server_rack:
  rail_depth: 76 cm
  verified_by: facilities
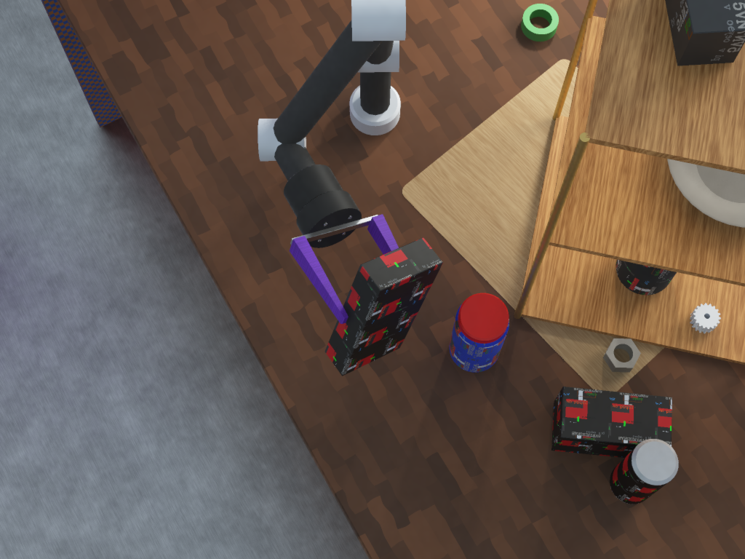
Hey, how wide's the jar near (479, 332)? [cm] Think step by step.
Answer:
Depth ≈ 137.2 cm
Opposite edges: (453, 326), (504, 339)
Apparent size = √((504 - 453)² + (339 - 326)²) = 53 px
Focal length ≈ 1150 px
Real size = depth · apparent size / focal length = 137.2 · 53 / 1150 = 6.3 cm
